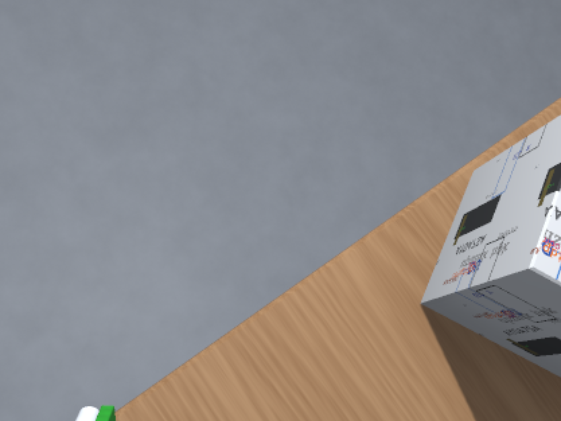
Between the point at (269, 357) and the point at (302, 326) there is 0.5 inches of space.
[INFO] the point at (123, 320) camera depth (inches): 32
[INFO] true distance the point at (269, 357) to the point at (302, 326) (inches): 0.5
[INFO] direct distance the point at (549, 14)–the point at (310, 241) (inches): 20.1
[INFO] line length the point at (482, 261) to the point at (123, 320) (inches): 26.6
